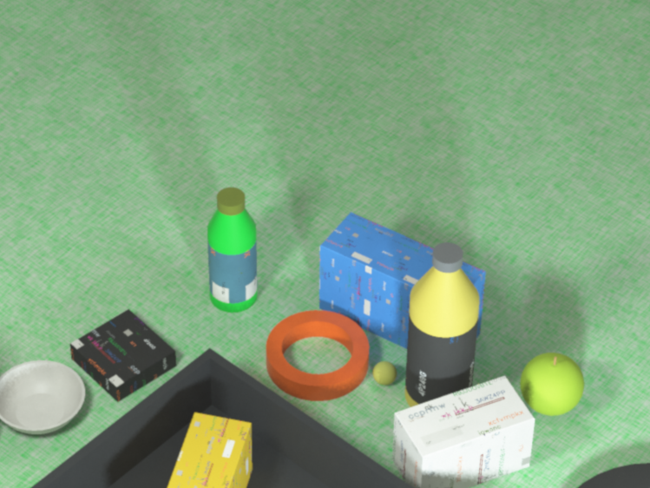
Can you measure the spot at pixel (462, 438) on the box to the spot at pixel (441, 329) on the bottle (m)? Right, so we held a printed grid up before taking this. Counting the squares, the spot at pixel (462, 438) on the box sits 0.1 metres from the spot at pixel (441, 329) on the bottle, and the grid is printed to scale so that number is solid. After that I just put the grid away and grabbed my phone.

0.1 metres.

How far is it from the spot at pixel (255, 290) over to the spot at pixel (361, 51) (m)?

0.4 metres.

